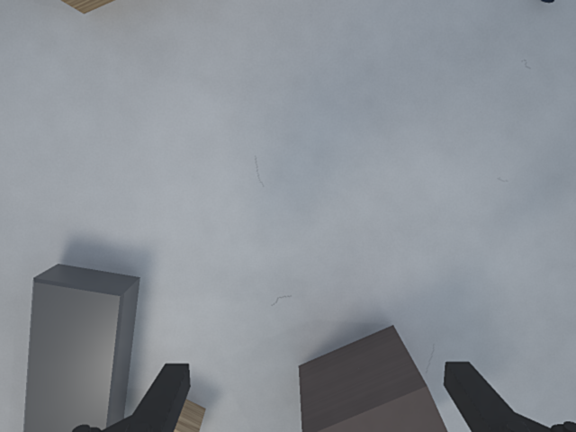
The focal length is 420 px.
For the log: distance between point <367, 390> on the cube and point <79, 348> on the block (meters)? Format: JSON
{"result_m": 0.135}

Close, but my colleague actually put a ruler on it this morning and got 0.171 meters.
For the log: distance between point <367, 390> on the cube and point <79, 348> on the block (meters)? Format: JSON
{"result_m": 0.171}

